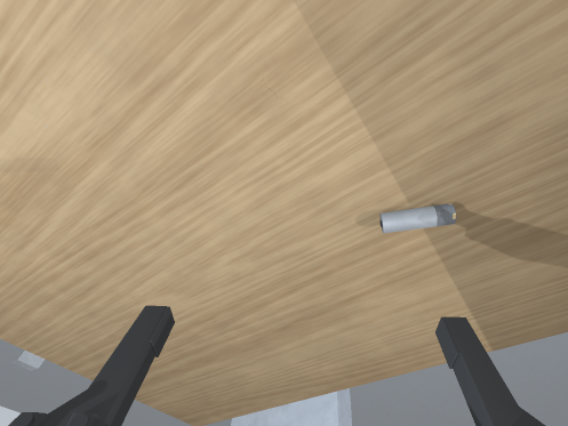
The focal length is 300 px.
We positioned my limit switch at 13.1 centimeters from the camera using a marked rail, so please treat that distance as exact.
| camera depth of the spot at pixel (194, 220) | 34.3 centimeters |
